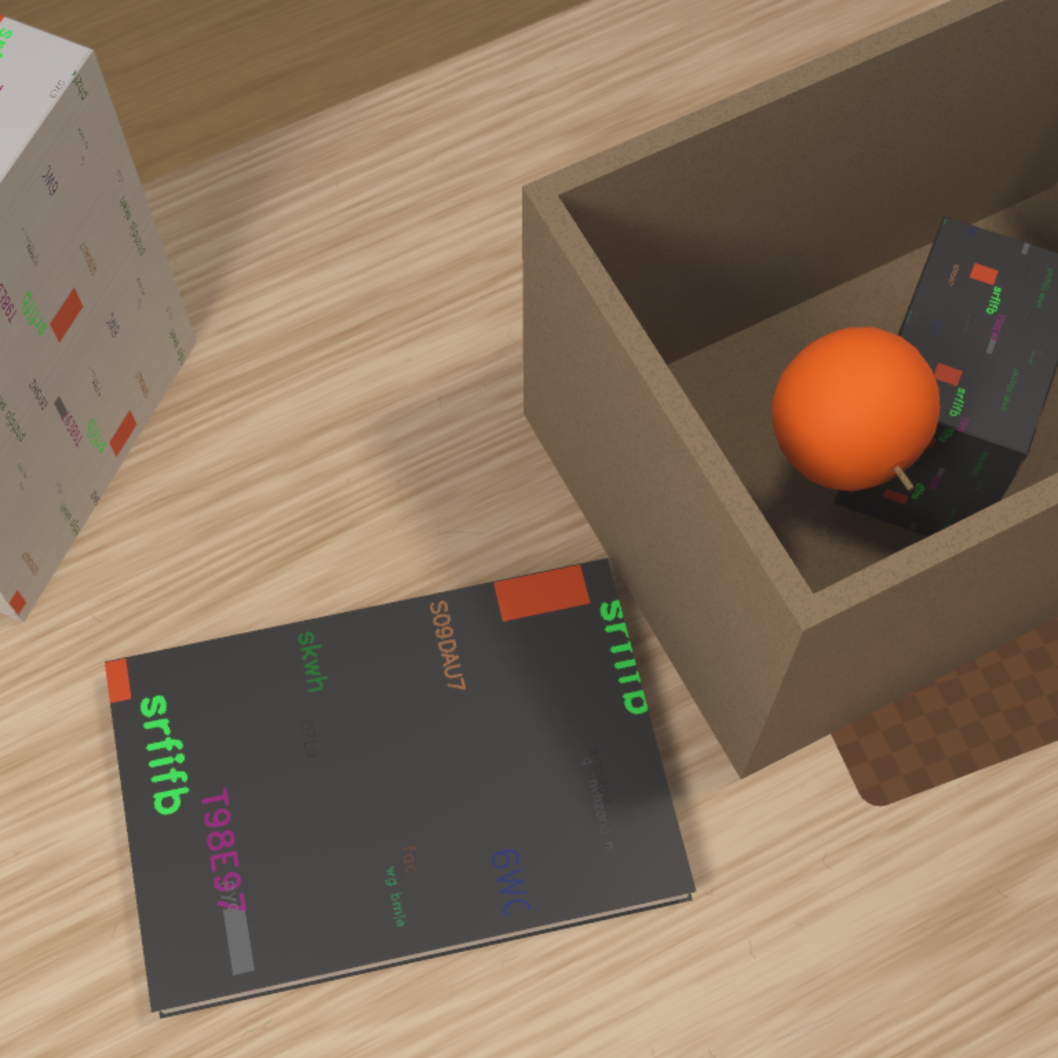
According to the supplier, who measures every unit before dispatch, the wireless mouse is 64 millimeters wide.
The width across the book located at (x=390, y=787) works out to 153 millimeters.
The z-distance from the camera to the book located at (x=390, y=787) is 675 millimeters.
